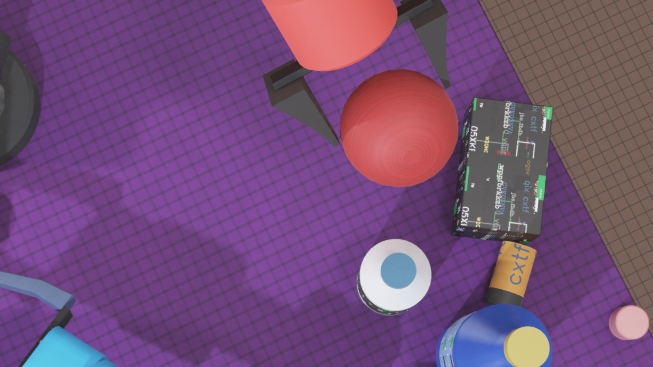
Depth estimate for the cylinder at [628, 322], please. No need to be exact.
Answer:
around 46 in
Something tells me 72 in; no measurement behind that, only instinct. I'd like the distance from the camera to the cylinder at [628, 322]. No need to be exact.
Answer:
around 46 in
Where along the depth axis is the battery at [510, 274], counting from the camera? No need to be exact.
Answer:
around 46 in
